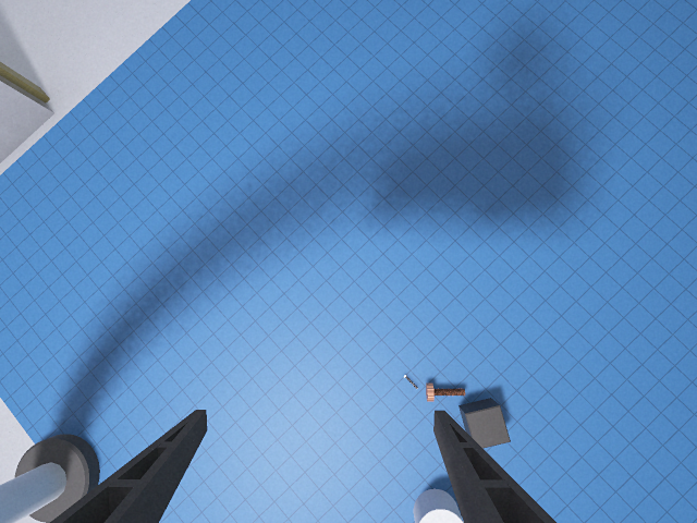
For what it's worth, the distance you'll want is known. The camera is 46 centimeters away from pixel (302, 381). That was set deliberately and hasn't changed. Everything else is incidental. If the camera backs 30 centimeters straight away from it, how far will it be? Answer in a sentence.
That comes to 76 centimeters.

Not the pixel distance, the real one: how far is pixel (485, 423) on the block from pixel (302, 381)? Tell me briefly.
Straight line: 20.1 centimeters.

